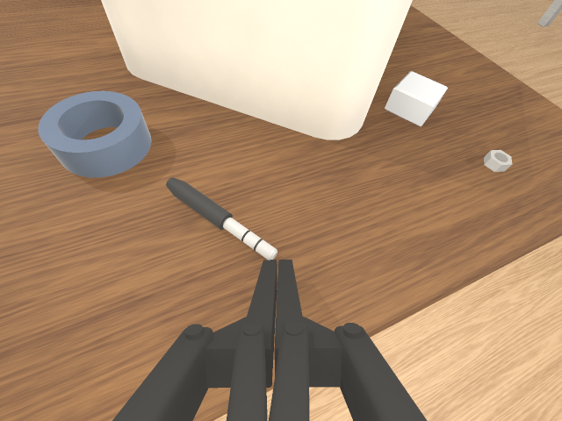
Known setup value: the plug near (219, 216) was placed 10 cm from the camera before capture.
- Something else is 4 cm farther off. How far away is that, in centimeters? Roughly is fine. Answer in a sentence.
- It works out to 14 cm.
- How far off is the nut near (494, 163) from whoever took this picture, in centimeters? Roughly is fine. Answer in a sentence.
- The distance between the lens and the nut near (494, 163) is 13 cm.
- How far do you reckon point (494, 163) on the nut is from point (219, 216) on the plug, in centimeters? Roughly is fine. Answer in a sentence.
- The direct distance between point (494, 163) on the nut and point (219, 216) on the plug works out to 13 cm.
